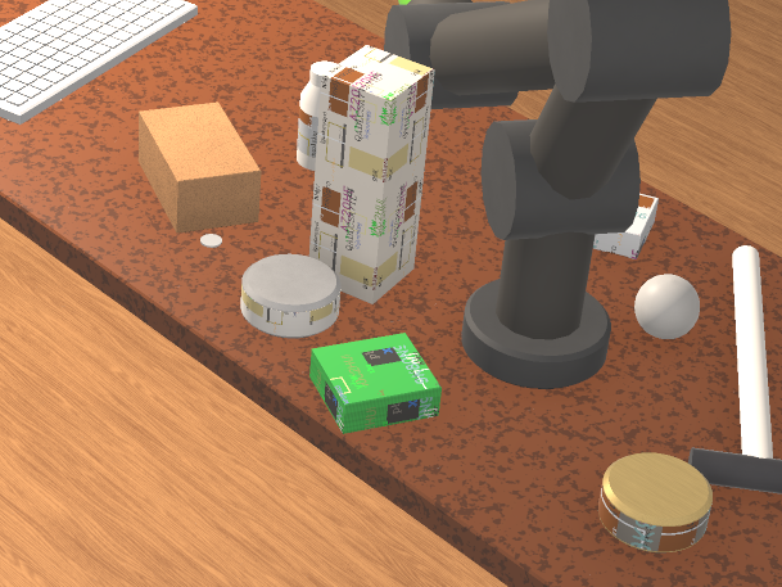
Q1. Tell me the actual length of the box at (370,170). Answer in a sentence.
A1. The true length of the box at (370,170), not its pixel size, is 0.22 m.

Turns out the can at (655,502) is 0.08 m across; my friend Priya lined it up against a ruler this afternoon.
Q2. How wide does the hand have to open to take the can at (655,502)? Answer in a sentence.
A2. Edge to edge, the can at (655,502) spans 0.08 m.

